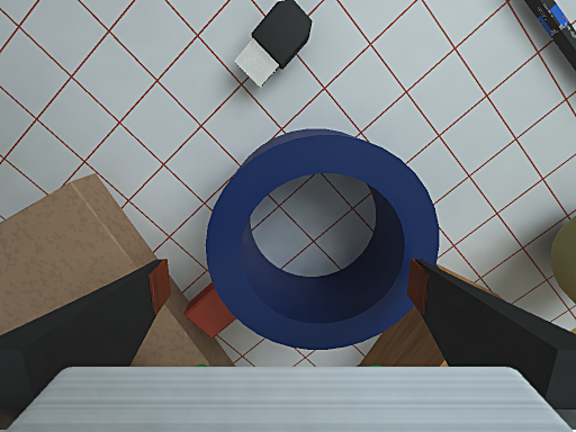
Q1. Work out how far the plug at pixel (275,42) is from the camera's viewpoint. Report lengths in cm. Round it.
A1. 15 cm

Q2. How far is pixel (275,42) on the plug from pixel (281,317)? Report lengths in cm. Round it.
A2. 13 cm

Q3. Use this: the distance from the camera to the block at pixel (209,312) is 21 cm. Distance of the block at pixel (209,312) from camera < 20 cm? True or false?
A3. false

